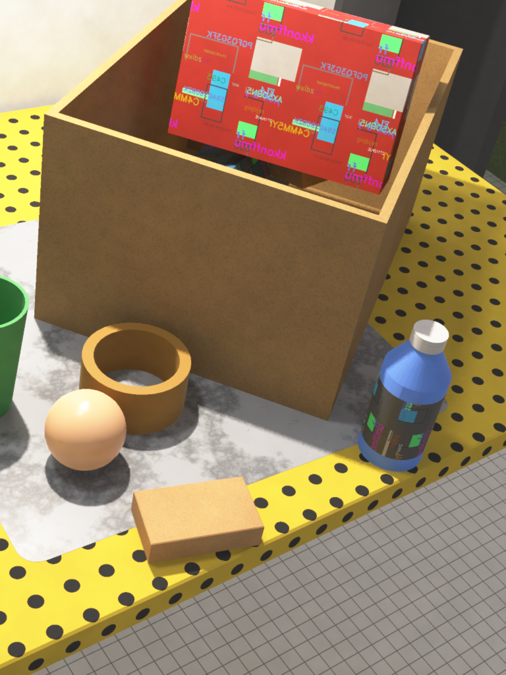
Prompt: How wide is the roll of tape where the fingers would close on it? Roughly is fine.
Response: About 9cm across.

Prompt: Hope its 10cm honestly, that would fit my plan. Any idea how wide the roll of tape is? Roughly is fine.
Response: The roll of tape: about 9cm.

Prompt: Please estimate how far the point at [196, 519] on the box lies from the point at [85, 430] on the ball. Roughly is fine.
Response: Roughly 11cm.

